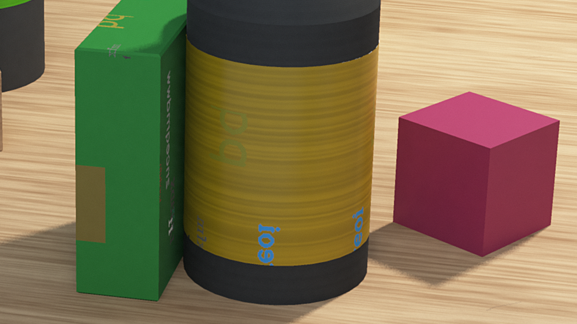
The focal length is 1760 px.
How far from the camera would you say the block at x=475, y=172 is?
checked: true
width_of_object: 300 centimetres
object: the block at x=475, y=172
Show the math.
300 centimetres can't be right, so I'll go by the picture.
True span ≈ 6.0 cm
Edges: (396, 167), (554, 180)
Apparent span = √((554 - 396)² + (180 - 167)²) = 159 px
Distance from the camera = focal length × true span / apparent span = 1760 × 6.0 / 159 = 66.4 cm
